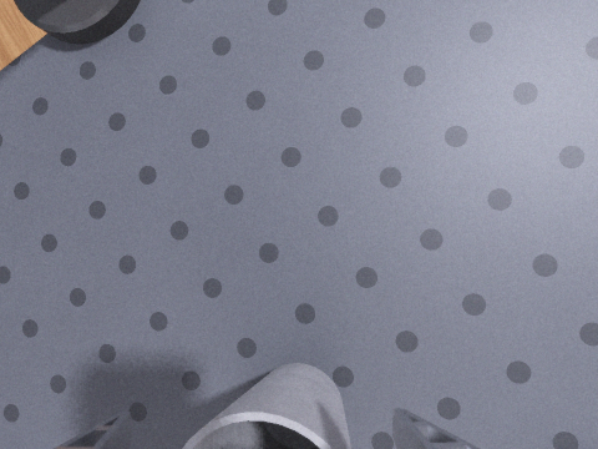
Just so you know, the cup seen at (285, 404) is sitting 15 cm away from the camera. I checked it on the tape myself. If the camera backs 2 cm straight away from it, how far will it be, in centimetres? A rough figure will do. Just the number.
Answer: 17
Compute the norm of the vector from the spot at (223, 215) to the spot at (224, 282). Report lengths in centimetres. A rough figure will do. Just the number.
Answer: 4
